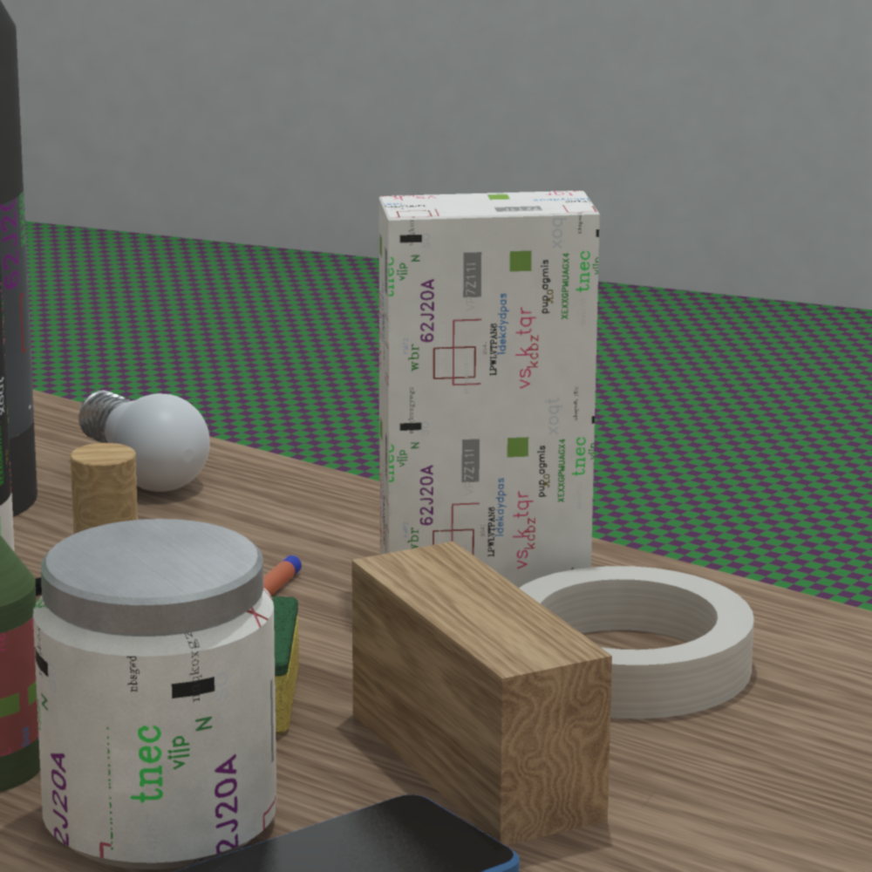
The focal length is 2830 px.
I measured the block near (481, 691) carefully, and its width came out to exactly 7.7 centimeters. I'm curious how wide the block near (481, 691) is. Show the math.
Actual span ~ 7.7 cm (given)
So the width is 7.7 cm.
